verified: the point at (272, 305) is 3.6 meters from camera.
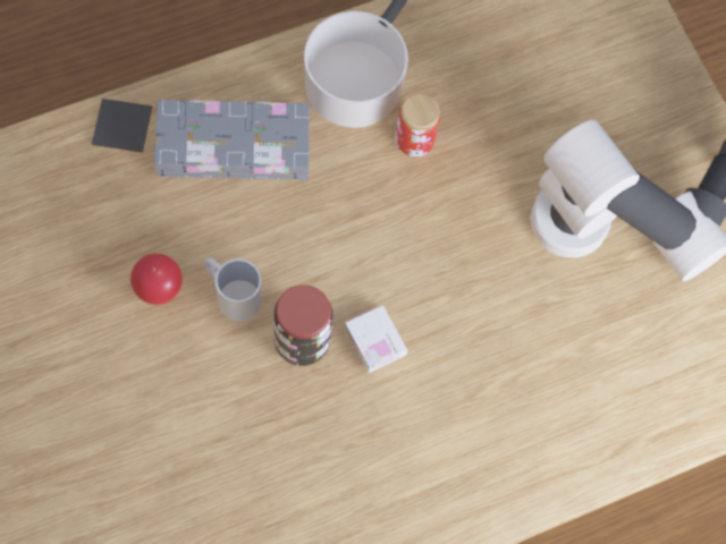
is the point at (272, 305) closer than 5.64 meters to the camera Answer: Yes.
